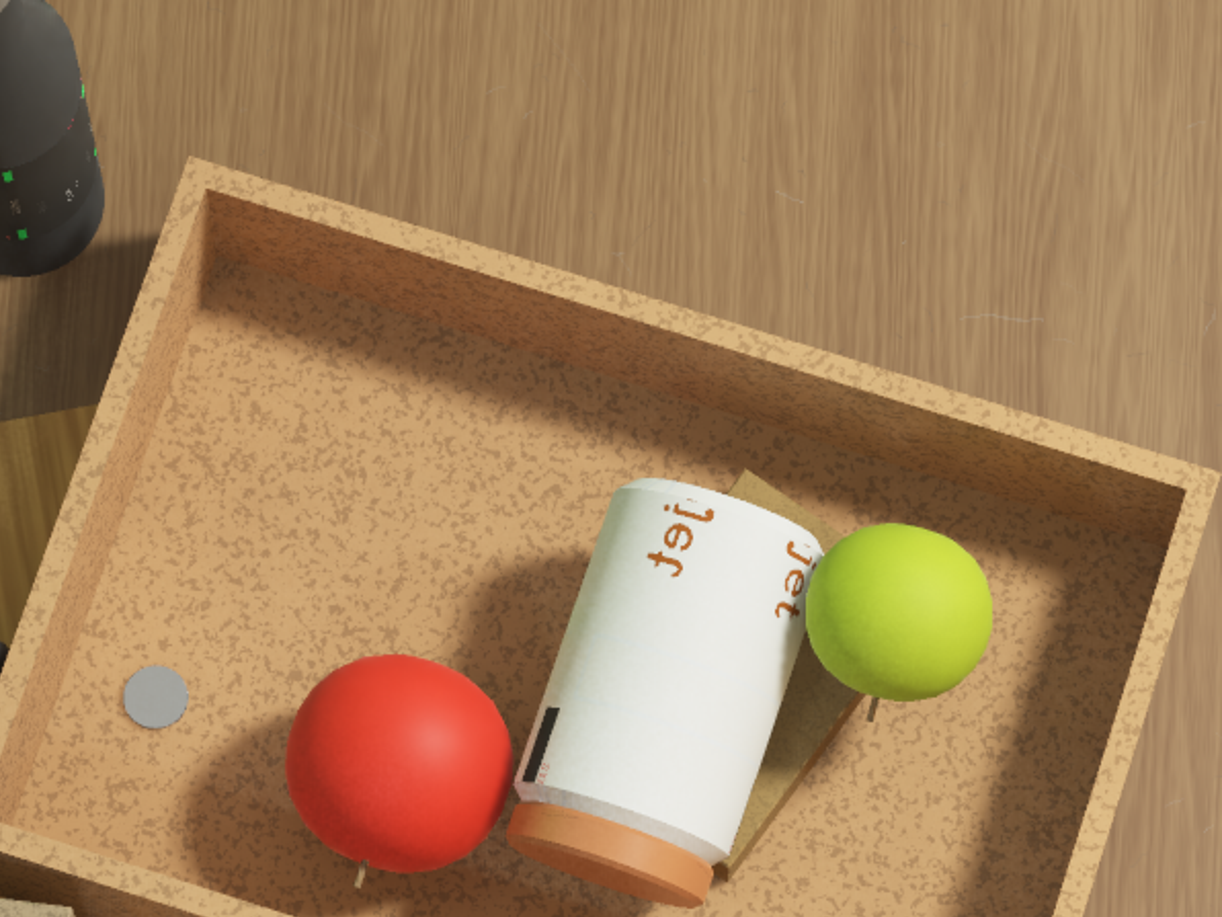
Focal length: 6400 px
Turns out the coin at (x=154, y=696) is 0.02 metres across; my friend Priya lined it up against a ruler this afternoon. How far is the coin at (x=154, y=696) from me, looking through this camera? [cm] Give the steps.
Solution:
True span = 2.0 cm (given)
Edges: (127, 683), (184, 711)
Apparent span = sqrt((184 - 127)^2 + (711 - 683)^2) = 64 px
Distance from the camera = focal length * true span / apparent span = 6400 * 2.0 / 64 = 200.0 cm
